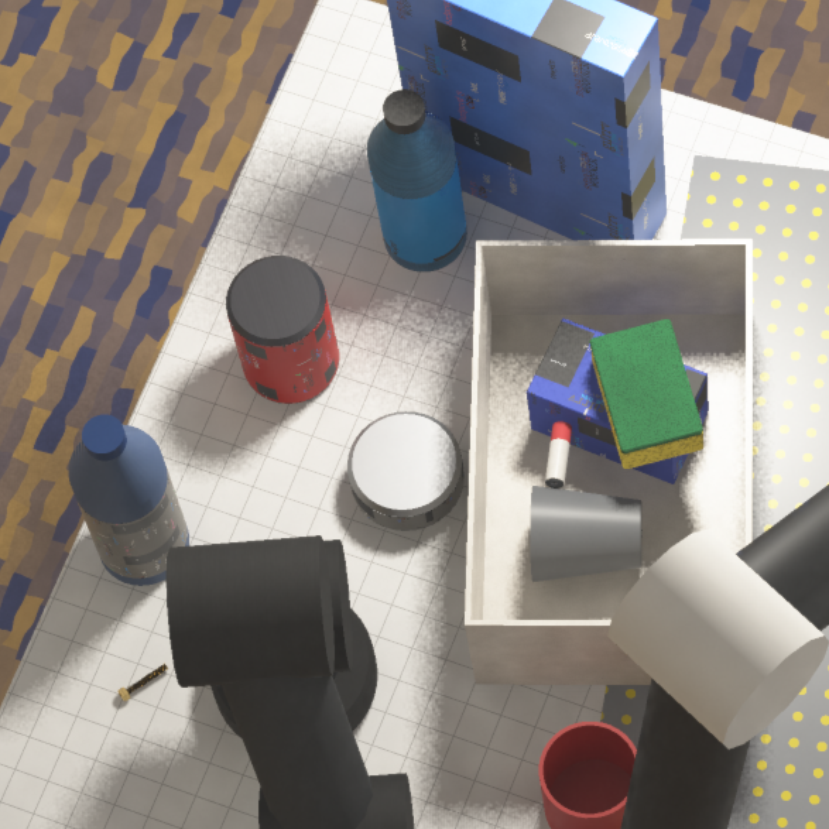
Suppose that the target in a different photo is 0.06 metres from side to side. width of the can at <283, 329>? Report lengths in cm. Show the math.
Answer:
Depth ≈ 290.6 cm
Edge pixels: (235, 341), (331, 317)
Span in pixels = √((331 - 235)² + (341 - 317)²) = 99 px
Focal length ≈ 3980 px
True span = depth × span in pixels / focal length = 290.6 × 99 / 3980 = 7.2 cm
